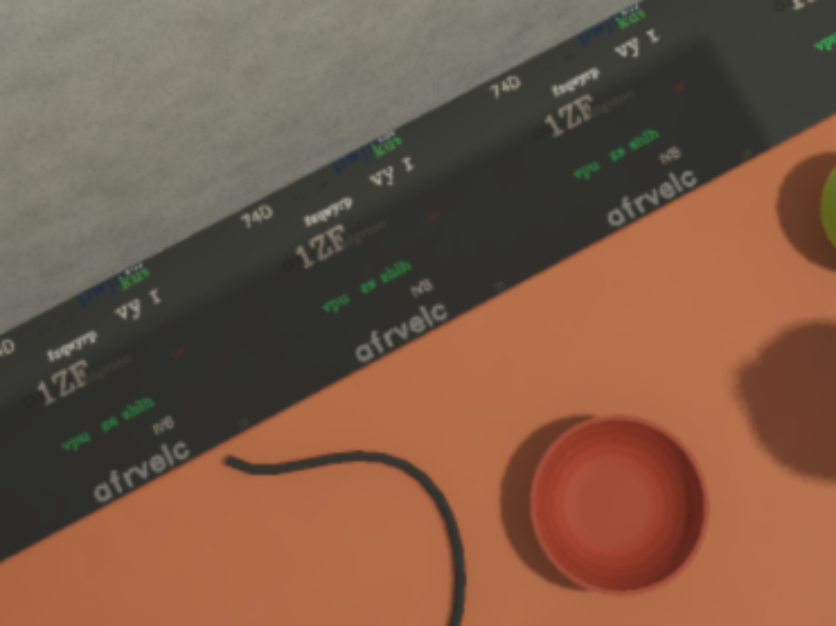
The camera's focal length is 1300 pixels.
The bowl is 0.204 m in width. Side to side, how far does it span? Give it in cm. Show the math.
Real size = 20.4 cm (as stated)
There's nothing to calculate: the width is 20.4 cm.
